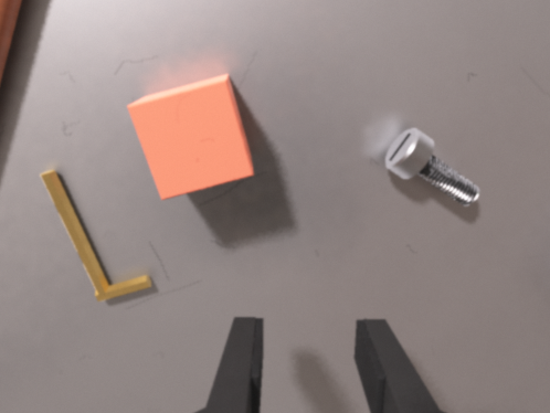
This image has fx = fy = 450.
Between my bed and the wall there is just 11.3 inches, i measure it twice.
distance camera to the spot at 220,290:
6.5 inches
